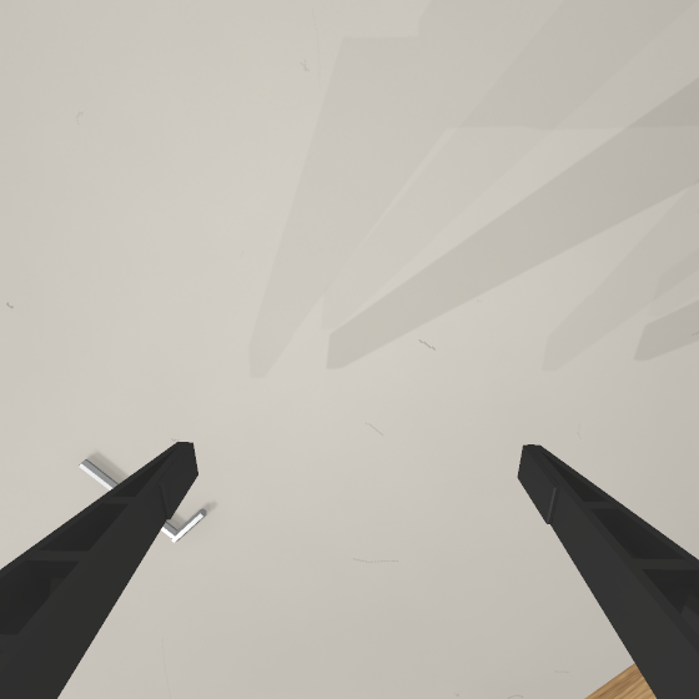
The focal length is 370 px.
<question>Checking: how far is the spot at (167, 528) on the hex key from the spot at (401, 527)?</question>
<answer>~8.4 centimeters.</answer>
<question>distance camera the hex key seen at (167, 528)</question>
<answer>~13.1 centimeters.</answer>
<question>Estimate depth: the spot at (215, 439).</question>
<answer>~12.5 centimeters.</answer>
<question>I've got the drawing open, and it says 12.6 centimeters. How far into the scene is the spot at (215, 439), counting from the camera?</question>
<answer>12.6 centimeters.</answer>
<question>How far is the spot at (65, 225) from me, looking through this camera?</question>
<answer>~10.8 centimeters.</answer>
